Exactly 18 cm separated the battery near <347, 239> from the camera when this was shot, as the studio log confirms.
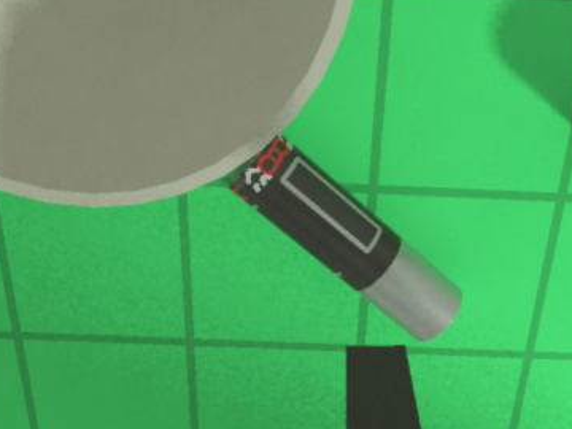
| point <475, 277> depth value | 20.7 cm |
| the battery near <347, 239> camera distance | 18 cm |
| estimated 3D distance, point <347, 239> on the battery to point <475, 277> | 5.8 cm |
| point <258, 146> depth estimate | 15.5 cm |
